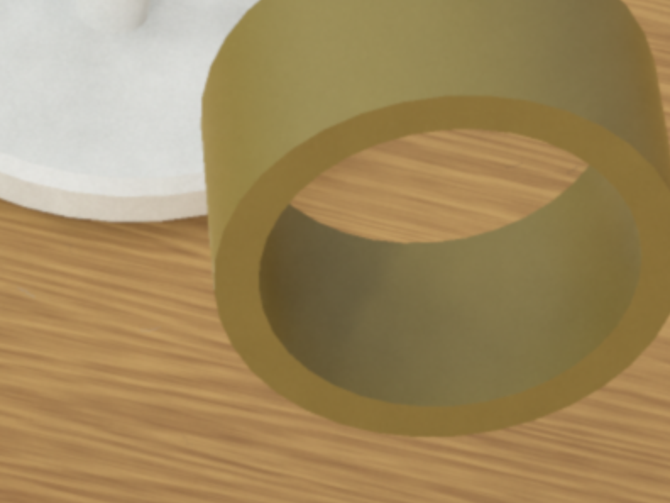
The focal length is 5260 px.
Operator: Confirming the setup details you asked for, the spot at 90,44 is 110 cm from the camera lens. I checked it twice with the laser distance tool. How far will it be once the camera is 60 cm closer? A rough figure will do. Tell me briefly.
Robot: Going by the figure you gave, it's 50 cm.
